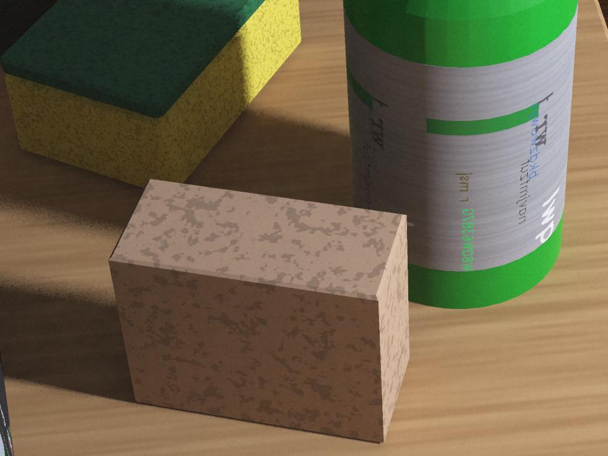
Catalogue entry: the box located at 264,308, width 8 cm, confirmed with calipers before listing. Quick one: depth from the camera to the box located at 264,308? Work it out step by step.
True size = 8.0 cm (your figure)
Edge pixels: (114, 289), (408, 330)
Size in the image = √((408 - 114)² + (330 - 289)²) = 297 px
Focal length ≈ 1690 px
Distance = focal length × true size / size in the image = 1690 × 8.0 / 297 = 45.5 cm
